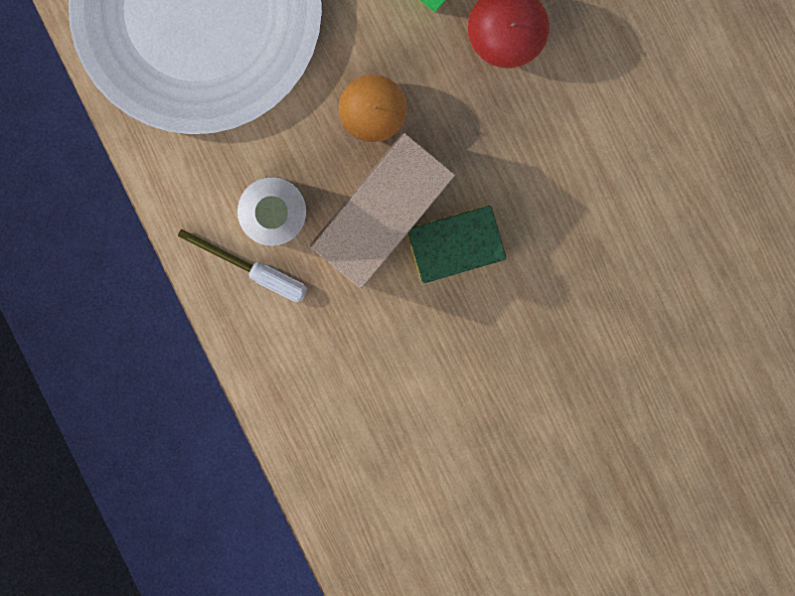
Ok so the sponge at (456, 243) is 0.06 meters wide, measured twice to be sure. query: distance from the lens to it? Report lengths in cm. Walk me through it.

Real span = 6.0 cm (as stated)
Edges: (448, 217), (464, 271)
Apparent span = √((464 − 448)² + (271 − 217)²) = 56 px
Focal length ≈ 2040 px
Distance from the camera = focal length × real span / apparent span = 2040 × 6.0 / 56 = 218.6 cm
